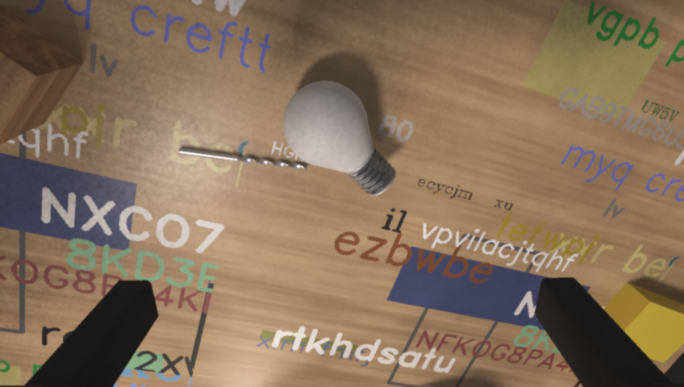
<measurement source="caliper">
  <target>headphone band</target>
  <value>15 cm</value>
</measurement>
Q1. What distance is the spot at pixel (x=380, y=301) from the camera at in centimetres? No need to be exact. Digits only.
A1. 23

